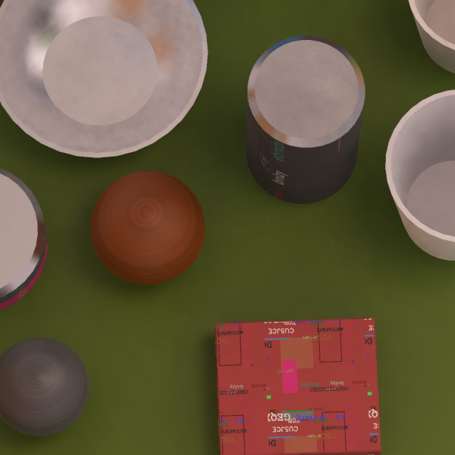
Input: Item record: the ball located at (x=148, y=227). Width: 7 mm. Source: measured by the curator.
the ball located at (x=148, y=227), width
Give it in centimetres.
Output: Roughly 7 centimetres. The 7 mm figure must have the wrong number or unit.
